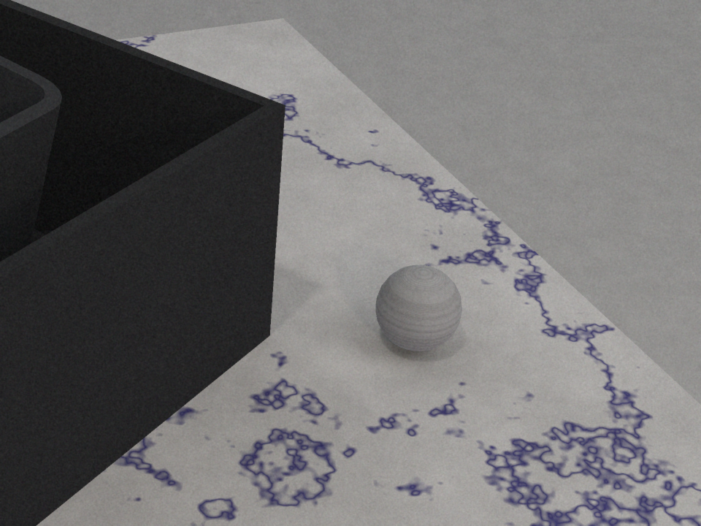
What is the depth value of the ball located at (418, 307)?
58.6 cm or so.
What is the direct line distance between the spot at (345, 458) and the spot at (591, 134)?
About 206.7 cm.
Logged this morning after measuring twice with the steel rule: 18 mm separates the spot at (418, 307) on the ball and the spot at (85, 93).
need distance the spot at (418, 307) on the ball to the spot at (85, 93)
I think there's been a mix-up: it looks like 18 cm, not 18 mm.
